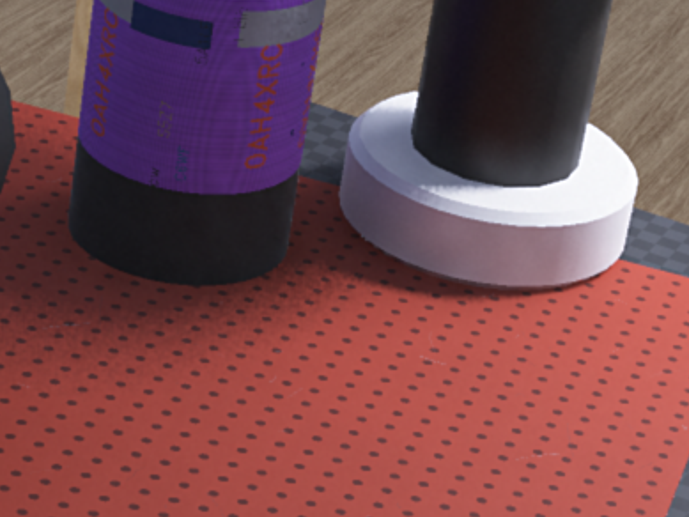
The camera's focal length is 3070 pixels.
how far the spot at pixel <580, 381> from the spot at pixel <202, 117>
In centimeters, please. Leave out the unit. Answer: 17.4
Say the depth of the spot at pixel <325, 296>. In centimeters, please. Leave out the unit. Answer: 119.3
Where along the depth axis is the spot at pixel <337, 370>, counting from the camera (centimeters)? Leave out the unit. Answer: 114.3
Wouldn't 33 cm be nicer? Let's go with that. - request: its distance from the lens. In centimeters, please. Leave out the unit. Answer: 114.3
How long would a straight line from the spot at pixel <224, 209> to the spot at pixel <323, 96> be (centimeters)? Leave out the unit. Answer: 249.5
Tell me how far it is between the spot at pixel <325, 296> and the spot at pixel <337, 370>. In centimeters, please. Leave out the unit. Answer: 5.7
